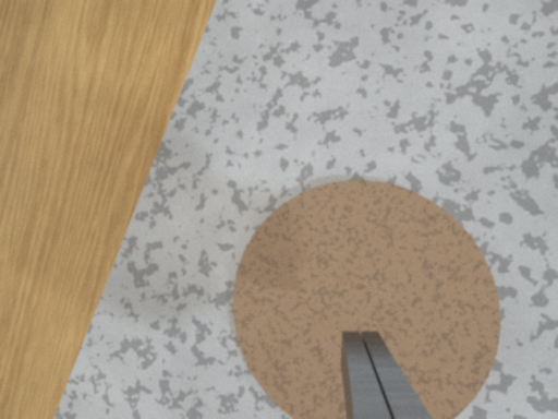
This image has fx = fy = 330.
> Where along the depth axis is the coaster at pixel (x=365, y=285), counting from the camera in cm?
12.8 centimetres.
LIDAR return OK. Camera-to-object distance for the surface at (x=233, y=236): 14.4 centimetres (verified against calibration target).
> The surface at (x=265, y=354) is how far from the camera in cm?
13.4 centimetres.
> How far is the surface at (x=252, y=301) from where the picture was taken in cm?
13.6 centimetres.
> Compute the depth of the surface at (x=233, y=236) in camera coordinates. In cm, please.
14.4 centimetres.
